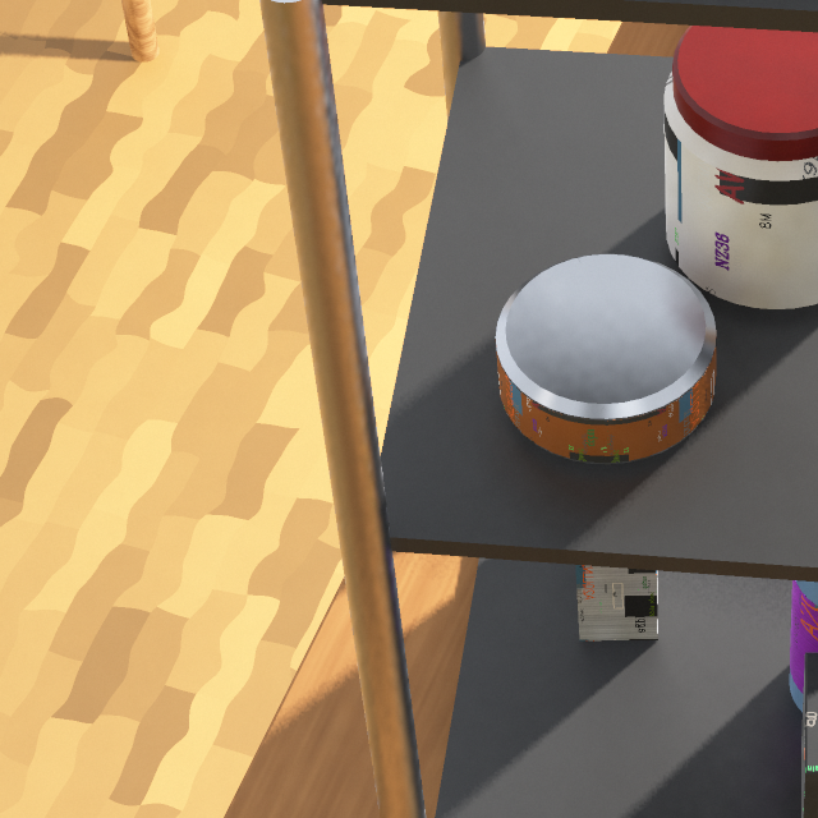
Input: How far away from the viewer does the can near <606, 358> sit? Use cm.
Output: 119.2
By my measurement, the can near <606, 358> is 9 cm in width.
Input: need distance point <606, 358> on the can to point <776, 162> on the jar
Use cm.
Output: 10.6
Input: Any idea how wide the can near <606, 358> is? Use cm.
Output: 9
